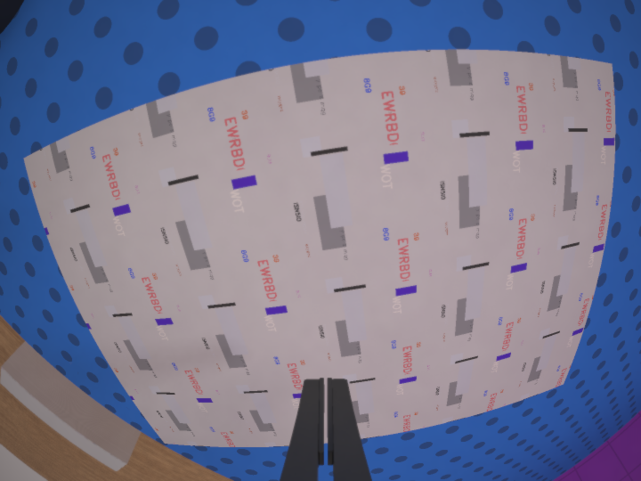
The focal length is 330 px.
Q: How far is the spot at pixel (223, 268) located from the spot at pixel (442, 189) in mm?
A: 97
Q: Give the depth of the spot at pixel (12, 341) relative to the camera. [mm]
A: 1152
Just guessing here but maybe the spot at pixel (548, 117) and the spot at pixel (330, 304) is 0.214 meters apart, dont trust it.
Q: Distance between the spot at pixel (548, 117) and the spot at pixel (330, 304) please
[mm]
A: 129
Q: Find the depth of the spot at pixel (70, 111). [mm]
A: 107
